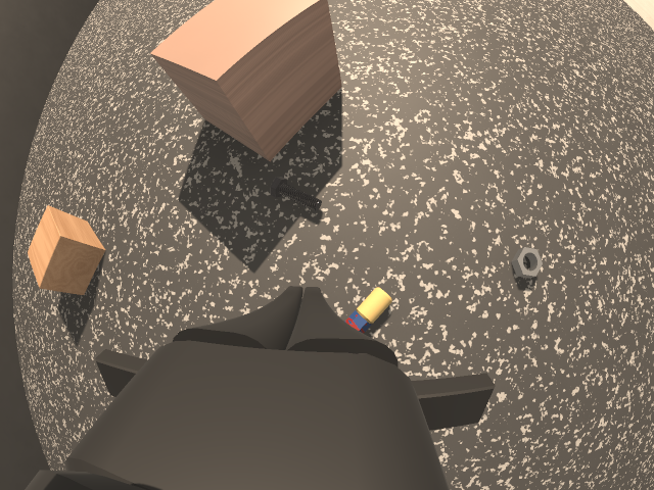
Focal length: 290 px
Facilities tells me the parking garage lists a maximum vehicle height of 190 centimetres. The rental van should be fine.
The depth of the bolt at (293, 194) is 13 centimetres.
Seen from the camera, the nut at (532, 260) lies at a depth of 11 centimetres.
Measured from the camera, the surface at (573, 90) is 13 centimetres away.
